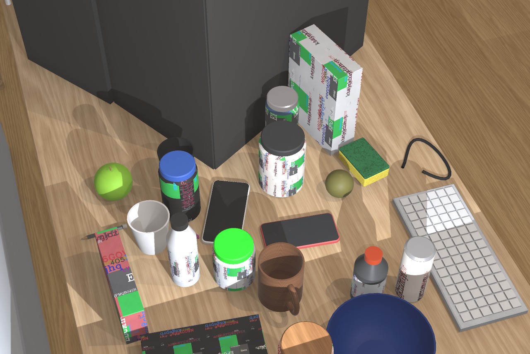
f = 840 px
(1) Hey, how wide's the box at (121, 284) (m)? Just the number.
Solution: 0.04
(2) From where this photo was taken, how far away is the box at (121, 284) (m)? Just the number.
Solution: 1.4
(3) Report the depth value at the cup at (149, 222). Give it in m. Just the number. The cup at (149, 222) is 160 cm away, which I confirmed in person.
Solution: 1.6
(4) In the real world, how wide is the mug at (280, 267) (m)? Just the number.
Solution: 0.08
